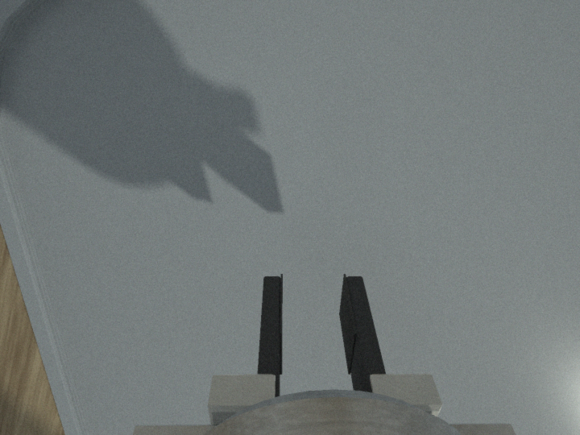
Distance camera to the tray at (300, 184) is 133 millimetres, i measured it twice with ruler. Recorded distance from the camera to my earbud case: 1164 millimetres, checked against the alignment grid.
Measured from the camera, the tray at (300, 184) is 133 millimetres away.
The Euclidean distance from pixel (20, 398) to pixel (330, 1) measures 208 millimetres.
